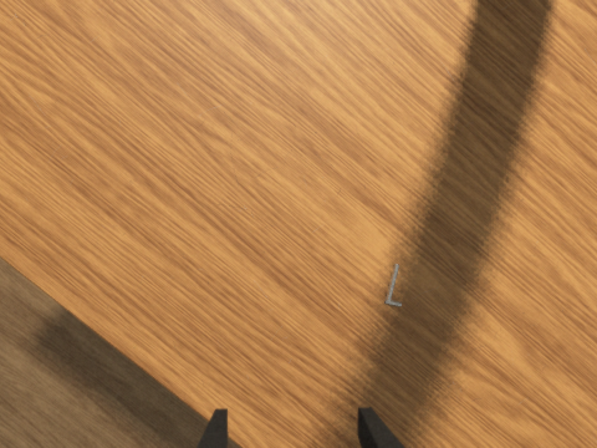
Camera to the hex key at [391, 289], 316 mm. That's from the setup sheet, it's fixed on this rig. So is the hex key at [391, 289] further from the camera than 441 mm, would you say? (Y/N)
N
